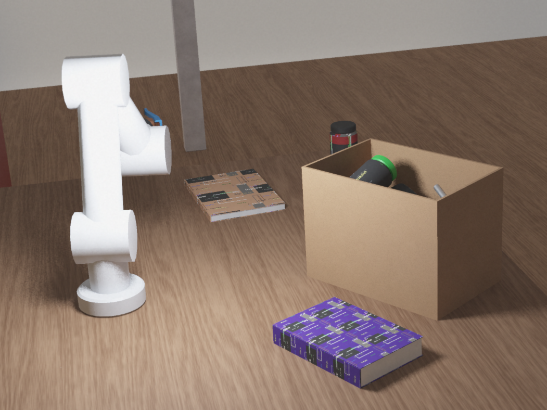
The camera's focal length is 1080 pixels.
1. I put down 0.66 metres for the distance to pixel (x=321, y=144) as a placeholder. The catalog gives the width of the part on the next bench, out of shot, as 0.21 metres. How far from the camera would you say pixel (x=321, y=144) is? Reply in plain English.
The depth is 5.12 metres.
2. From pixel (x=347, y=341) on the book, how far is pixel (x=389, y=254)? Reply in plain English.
0.22 metres or so.
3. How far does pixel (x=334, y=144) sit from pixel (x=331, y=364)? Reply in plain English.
My estimate is 0.88 metres.
